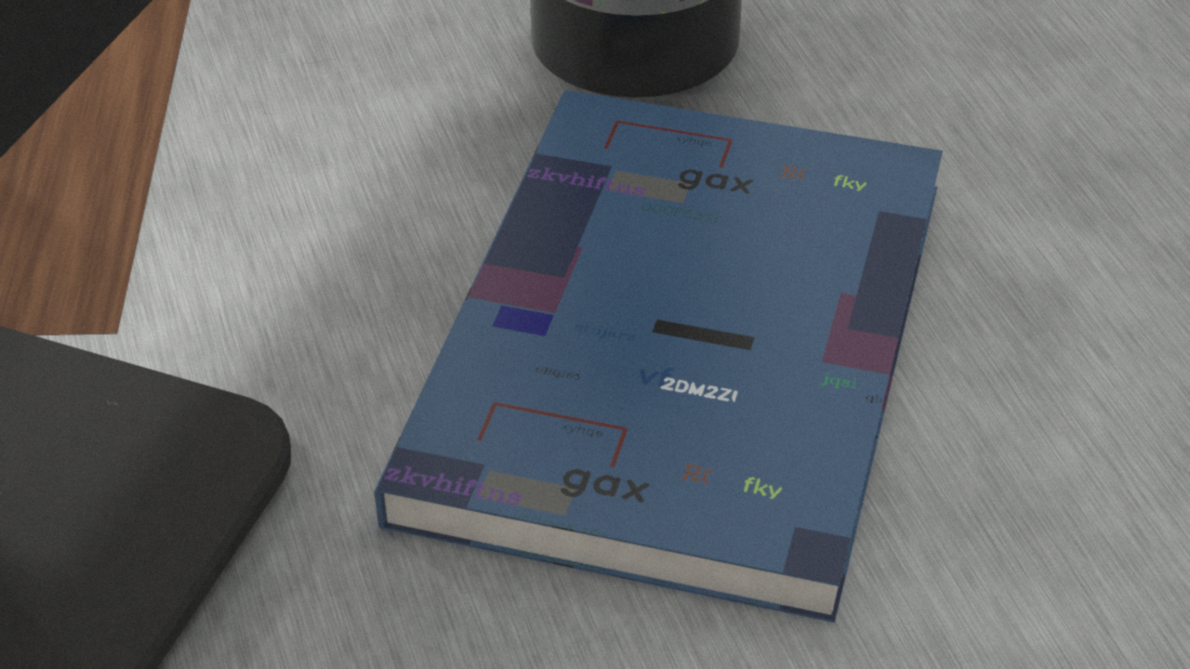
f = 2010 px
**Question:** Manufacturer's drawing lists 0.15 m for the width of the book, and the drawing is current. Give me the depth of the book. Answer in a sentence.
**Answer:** The book has a depth from the camera of 0.679 m.

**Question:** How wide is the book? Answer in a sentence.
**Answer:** The true width of the book is 0.15 m.

